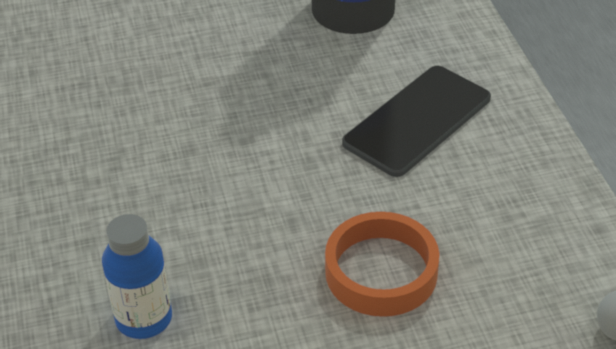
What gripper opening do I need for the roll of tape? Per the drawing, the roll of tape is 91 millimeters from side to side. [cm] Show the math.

Physical size = 9.1 cm (your figure)
No estimate is needed, so the answer is 9.1 cm.
